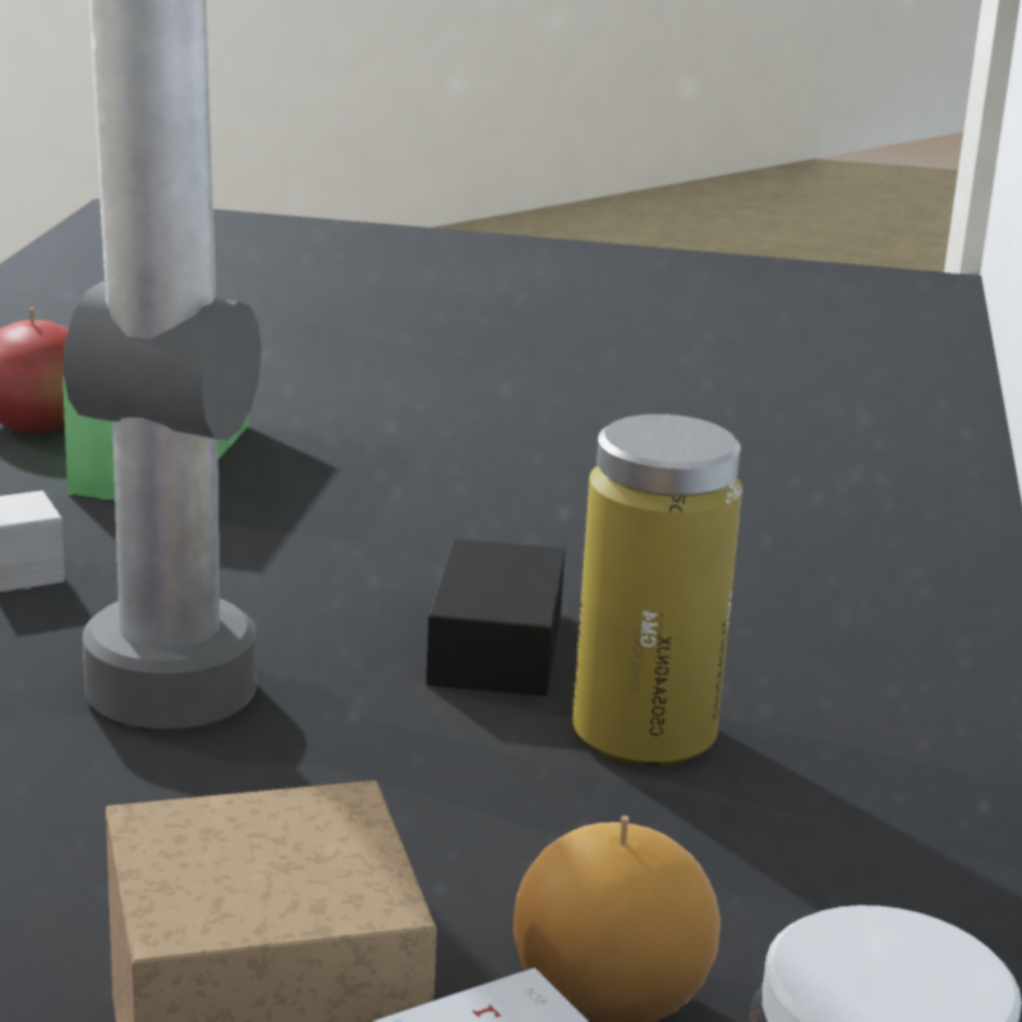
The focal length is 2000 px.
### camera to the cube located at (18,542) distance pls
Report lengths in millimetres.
Approximately 988 millimeters

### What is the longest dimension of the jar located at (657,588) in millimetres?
Approximately 149 millimeters

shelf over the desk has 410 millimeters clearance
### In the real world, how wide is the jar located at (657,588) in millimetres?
Approximately 62 millimeters

